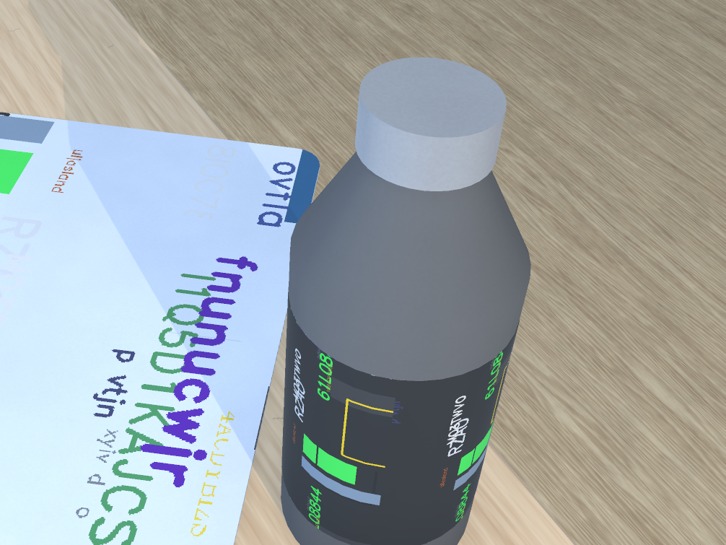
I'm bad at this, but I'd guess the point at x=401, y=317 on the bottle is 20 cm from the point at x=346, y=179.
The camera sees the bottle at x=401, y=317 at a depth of 21 cm.
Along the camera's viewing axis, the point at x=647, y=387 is 154.9 cm out.
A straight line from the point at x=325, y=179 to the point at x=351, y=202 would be 167.8 cm long.
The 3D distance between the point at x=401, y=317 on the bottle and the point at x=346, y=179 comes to 3.2 cm.
